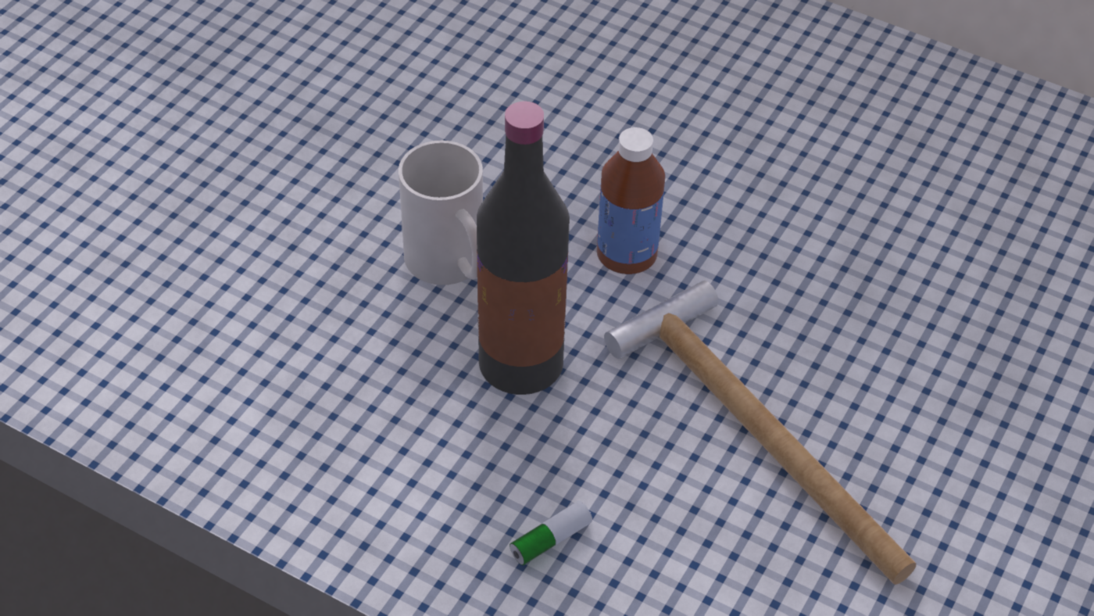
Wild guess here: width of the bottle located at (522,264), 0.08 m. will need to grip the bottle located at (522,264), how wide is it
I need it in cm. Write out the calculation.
Depth ~ 142.4 cm
Endpoints: (477, 248), (567, 248)
Apparent size = 567 - 477 = 90 px
Focal length ~ 1750 px
Physical size = depth * apparent size / focal length = 142.4 * 90 / 1750 = 7.3 cm
